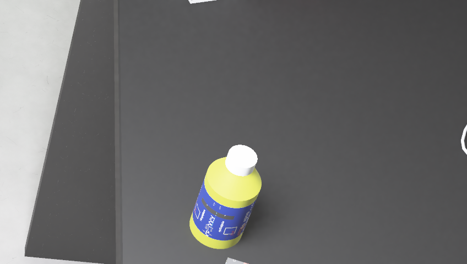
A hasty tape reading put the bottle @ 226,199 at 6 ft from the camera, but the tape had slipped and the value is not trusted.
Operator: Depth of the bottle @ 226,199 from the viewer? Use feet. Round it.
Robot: About 5 ft from the camera.
